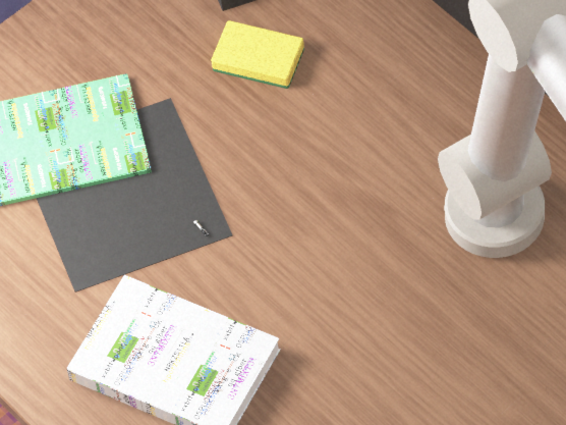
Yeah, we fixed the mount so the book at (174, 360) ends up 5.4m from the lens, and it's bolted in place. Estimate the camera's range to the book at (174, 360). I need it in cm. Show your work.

Depth = 540.0 cm (your figure)
There's nothing to calculate: the depth is 540.0 cm.
